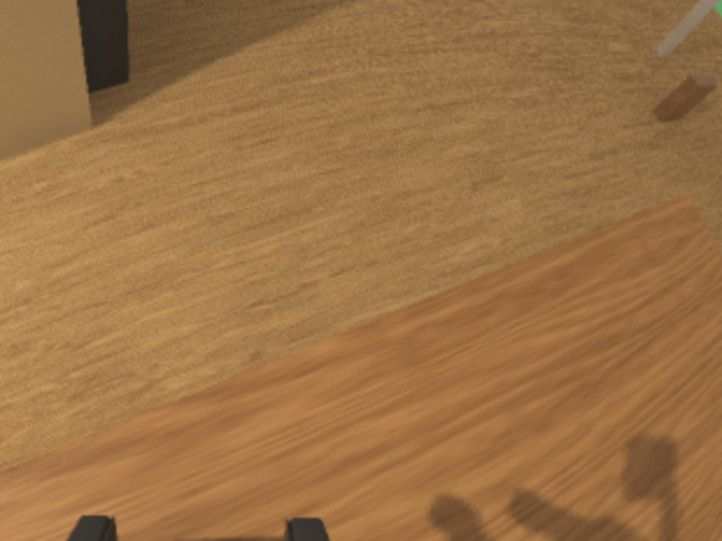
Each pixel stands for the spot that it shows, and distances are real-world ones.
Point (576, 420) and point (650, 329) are 0.142 metres apart.
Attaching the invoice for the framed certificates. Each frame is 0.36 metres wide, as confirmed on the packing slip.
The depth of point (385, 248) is 1.383 metres.
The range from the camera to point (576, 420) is 0.41 metres.
